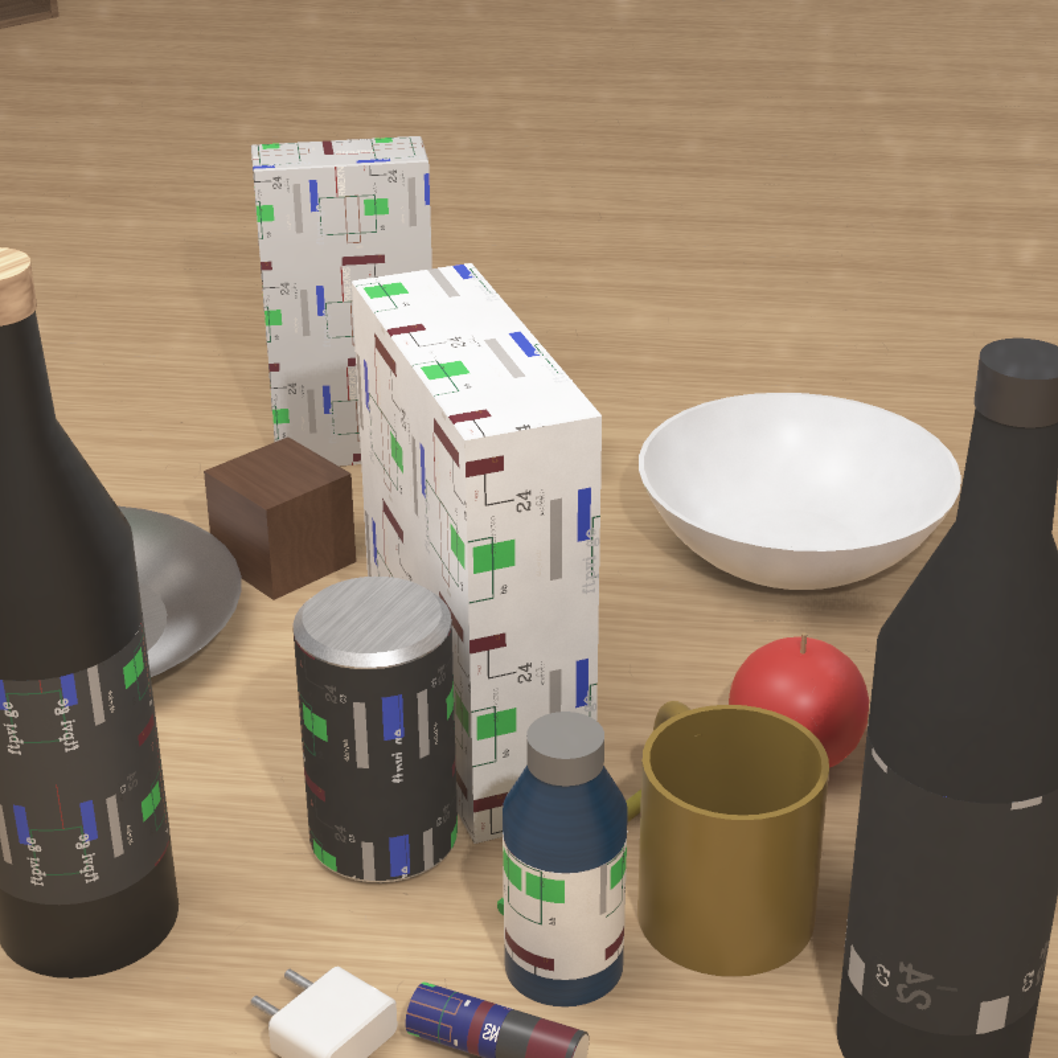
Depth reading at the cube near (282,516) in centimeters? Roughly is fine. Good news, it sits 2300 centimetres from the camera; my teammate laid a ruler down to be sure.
It looks closer to 104 centimetres, so I'd double-check that 2300 centimetres.
